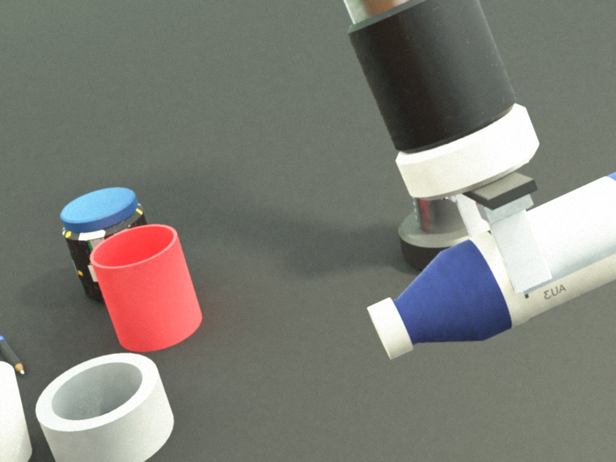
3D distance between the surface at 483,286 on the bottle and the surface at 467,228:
2.2 in.
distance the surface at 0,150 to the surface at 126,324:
32.1 in.
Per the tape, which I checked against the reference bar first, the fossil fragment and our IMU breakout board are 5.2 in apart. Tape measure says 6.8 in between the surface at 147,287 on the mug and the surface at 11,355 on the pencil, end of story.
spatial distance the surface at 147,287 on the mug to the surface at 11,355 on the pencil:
6.8 in.
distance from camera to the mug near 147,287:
32.8 in.
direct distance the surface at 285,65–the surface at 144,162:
16.7 in.
